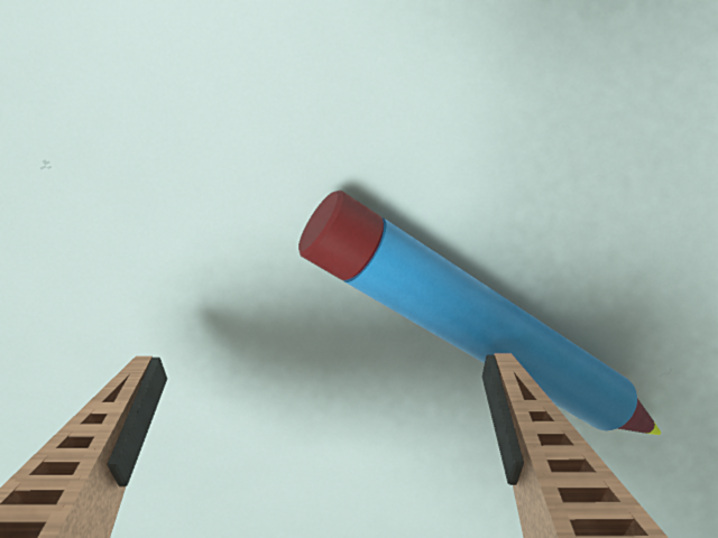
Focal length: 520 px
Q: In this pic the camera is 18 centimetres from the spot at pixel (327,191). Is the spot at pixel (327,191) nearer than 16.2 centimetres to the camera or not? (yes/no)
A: no
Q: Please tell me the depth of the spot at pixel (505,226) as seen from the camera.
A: 18.9 centimetres
